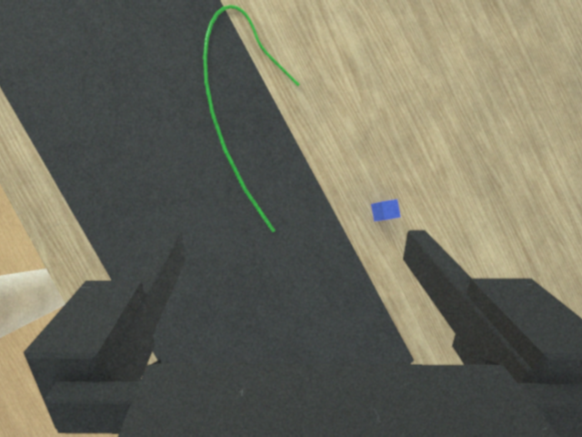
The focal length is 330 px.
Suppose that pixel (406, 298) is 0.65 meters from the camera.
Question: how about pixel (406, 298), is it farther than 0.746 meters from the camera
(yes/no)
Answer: No

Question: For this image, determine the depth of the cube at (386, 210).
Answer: About 0.612 meters

